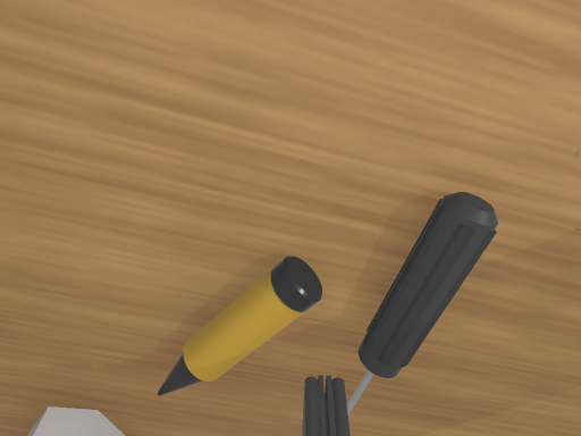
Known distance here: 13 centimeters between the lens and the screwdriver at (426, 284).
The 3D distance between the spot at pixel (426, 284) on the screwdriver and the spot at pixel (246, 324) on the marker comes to 6 centimeters.
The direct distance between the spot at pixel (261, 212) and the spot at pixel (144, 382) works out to 10 centimeters.
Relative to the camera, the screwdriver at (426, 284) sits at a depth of 13 centimeters.
